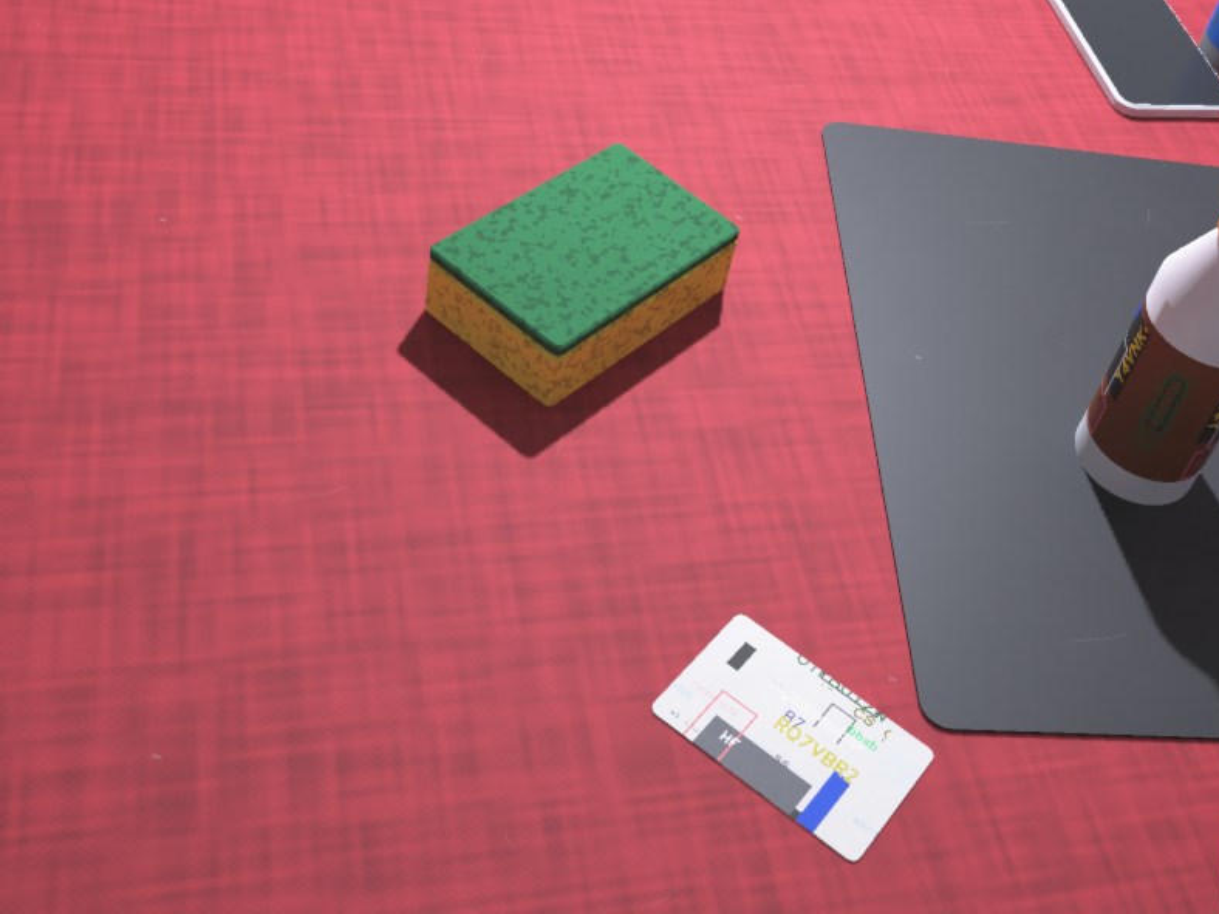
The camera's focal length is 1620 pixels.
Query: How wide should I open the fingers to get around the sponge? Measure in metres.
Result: 0.079 meters.
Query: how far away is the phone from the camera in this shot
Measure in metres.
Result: 0.919 meters.
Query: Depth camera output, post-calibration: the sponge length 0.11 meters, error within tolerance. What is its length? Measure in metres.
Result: 0.11 meters.
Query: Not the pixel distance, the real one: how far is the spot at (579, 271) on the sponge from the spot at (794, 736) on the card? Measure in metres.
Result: 0.194 meters.
